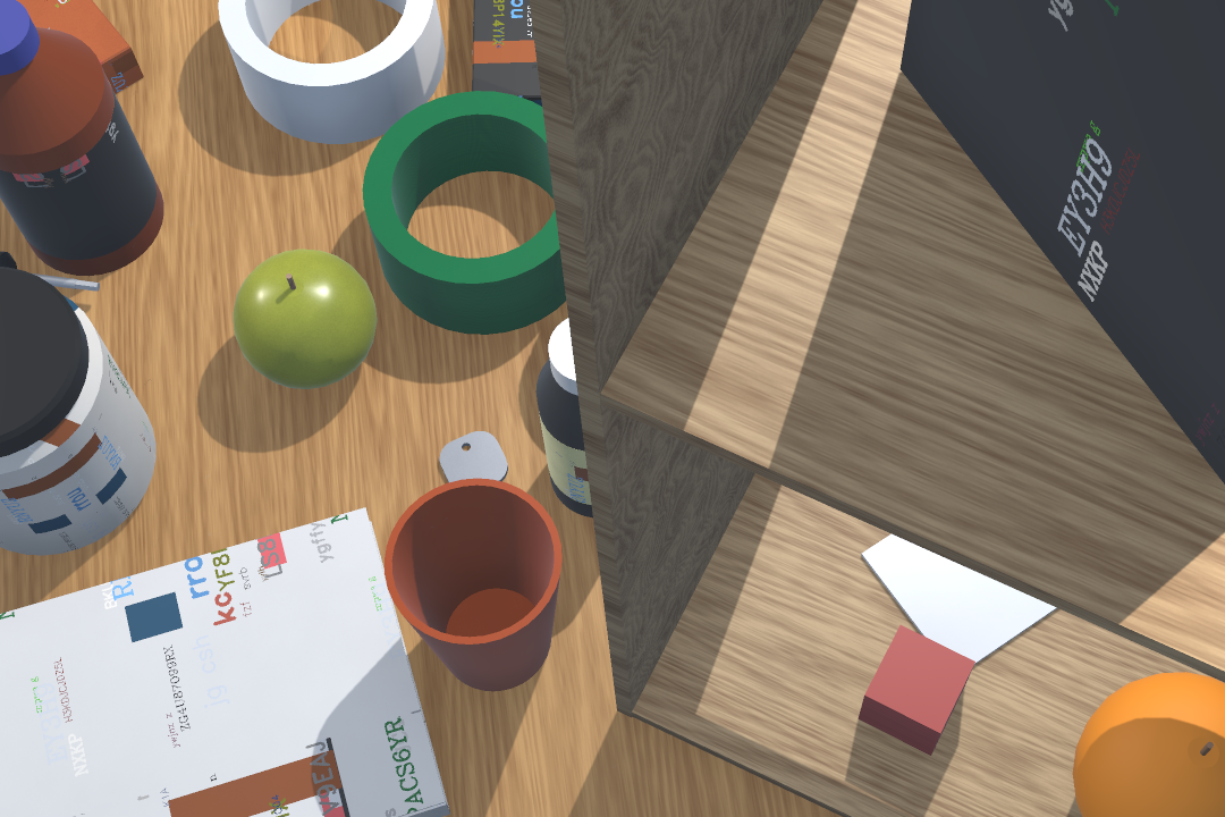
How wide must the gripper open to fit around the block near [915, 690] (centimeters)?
approx. 3.4 centimetres
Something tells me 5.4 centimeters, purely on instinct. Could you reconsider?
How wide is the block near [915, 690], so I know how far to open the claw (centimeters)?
approx. 3.4 centimetres
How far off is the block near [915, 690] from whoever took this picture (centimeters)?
approx. 77.1 centimetres
